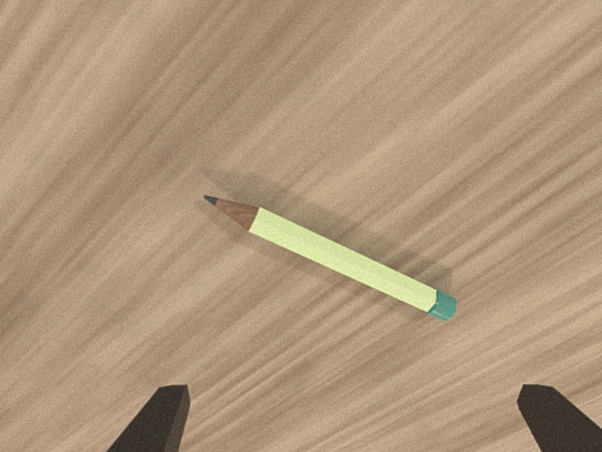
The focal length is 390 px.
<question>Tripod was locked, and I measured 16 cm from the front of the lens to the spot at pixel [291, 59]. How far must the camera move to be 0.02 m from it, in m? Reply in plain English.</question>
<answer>That would be 0.14 m.</answer>
